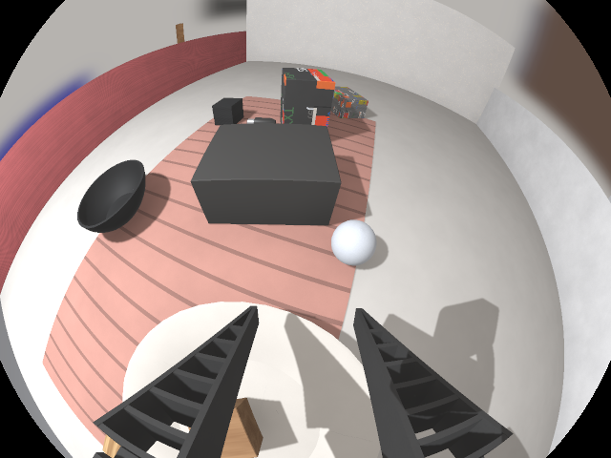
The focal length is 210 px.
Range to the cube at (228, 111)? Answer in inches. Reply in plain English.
About 11.3 inches from the camera.
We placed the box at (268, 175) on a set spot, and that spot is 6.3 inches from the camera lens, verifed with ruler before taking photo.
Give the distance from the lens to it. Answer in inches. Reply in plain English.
The depth is 6.3 inches.
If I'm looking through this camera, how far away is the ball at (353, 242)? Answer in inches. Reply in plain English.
6.3 inches from the camera.
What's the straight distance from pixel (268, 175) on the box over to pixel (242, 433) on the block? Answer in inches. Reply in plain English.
7.2 inches
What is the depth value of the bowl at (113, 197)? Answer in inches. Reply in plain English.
The depth is 7.8 inches.
